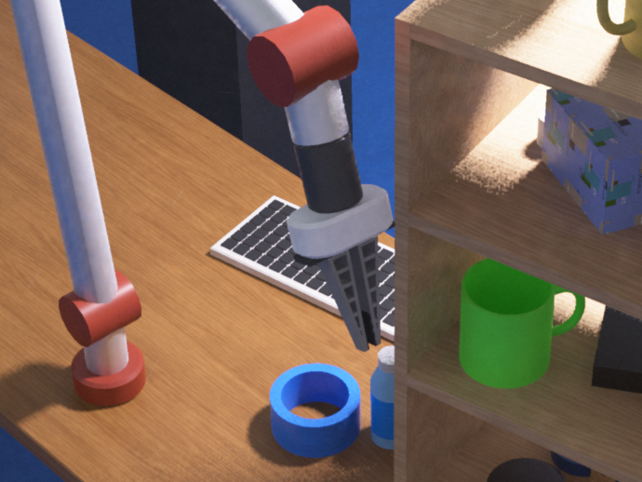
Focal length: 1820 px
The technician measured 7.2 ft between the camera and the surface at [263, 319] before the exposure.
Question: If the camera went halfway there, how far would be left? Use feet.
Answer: 3.6

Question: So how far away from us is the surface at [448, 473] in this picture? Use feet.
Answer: 6.5

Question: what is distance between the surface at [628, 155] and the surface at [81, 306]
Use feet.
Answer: 2.3

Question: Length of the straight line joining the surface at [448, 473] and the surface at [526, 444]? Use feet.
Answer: 0.3

